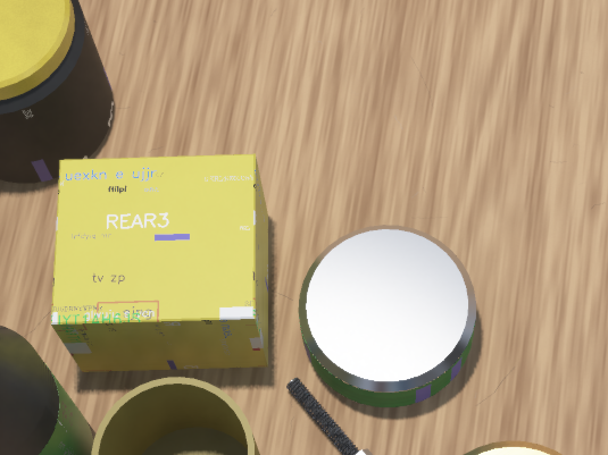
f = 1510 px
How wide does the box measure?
10.5 centimetres

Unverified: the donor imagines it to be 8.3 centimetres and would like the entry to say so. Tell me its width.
10.5 centimetres

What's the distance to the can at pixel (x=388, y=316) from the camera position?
71.5 centimetres

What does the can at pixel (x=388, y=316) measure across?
8.4 centimetres

